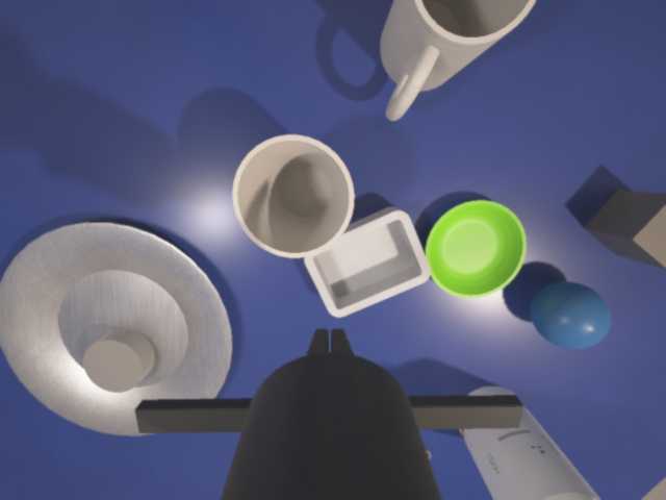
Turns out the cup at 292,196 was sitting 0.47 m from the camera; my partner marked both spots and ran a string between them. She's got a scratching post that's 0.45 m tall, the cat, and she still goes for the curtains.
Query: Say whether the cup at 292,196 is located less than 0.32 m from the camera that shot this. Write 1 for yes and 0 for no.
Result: 0
